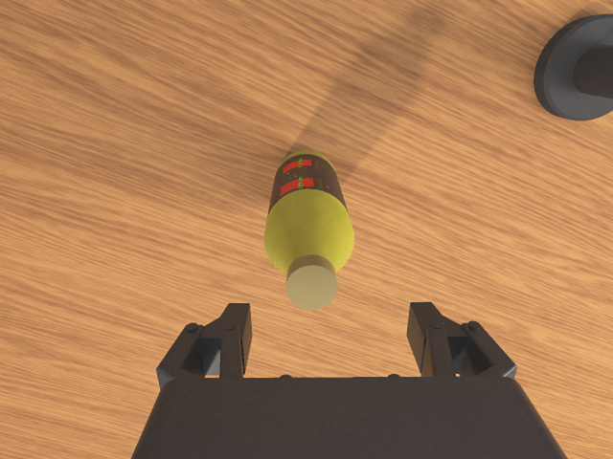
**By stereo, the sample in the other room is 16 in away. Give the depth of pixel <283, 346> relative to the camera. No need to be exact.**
20 in.

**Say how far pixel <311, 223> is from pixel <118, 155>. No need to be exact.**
10 in.

